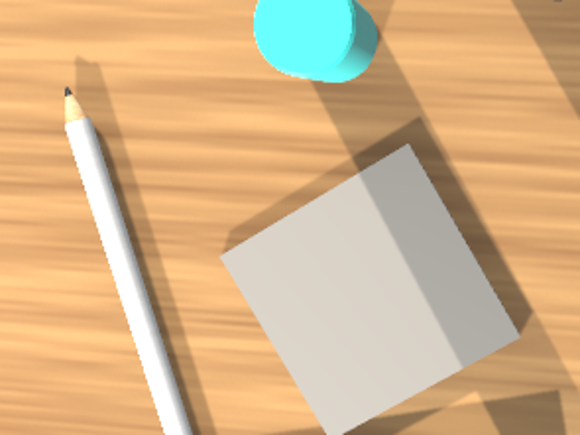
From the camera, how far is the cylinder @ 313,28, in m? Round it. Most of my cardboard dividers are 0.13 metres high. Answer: approx. 0.26 metres
